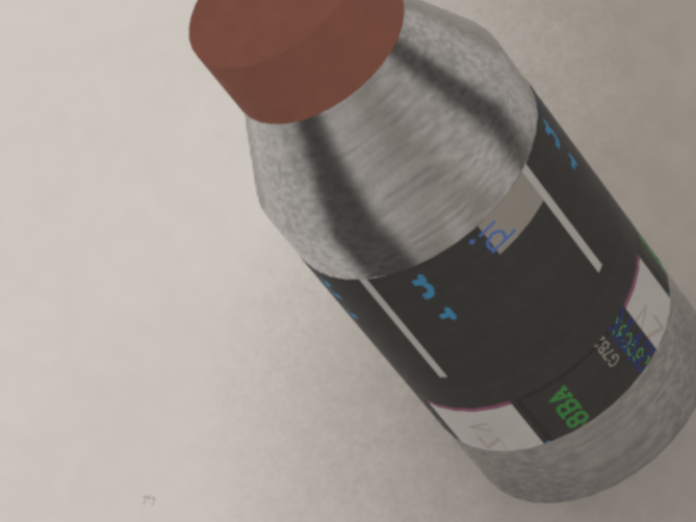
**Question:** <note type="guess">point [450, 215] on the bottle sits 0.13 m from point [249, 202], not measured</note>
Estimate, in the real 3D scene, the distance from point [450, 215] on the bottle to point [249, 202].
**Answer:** 0.14 m

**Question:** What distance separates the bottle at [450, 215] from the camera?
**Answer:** 0.51 m

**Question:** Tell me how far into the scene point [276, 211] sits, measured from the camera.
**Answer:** 0.52 m

